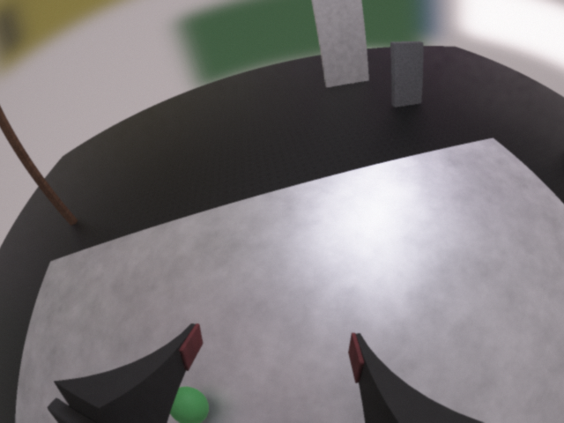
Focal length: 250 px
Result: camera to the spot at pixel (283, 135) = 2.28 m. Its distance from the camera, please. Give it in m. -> 2.28 m.
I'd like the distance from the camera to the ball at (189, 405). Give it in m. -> Roughly 0.22 m.
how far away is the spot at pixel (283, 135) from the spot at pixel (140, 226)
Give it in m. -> Roughly 1.5 m.
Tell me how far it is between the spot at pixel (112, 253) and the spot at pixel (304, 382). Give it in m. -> Roughly 0.51 m.
